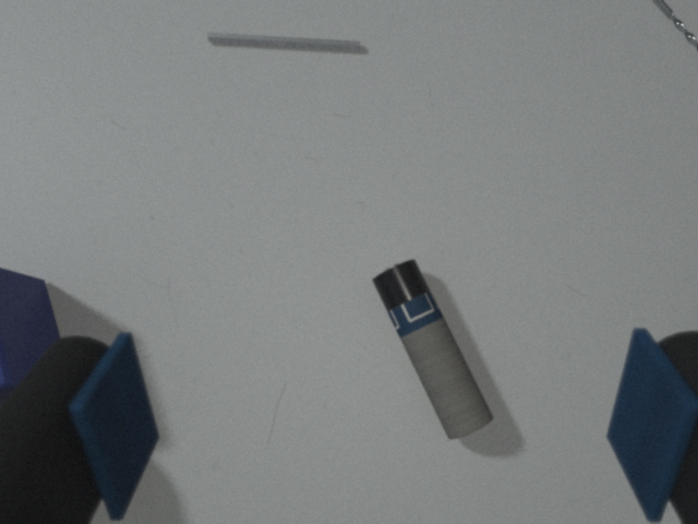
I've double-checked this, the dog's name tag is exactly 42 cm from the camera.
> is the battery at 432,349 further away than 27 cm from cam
no
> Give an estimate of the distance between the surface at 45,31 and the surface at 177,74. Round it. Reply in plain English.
Approximately 6 cm.
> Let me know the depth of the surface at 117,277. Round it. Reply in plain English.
22 cm, roughly.
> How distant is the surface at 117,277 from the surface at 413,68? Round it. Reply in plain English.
approx 15 cm
